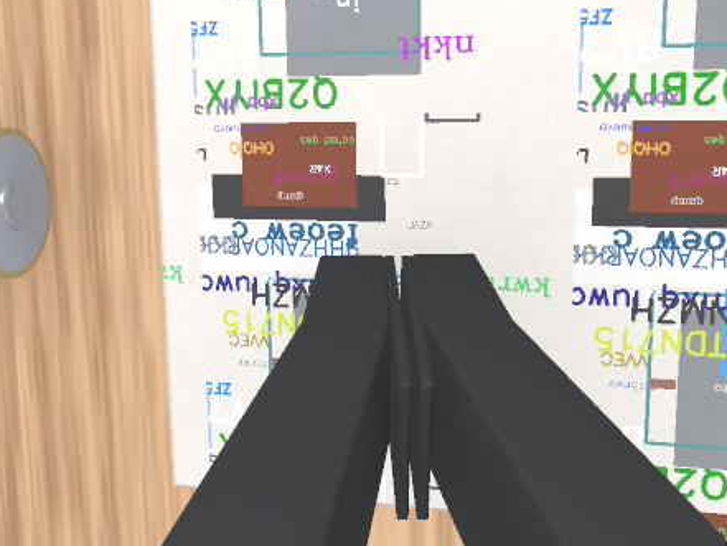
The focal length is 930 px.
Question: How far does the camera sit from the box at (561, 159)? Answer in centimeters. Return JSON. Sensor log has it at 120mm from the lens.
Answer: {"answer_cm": 12}

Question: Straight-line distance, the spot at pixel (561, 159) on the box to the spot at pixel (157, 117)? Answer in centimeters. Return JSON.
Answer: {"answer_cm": 5.6}

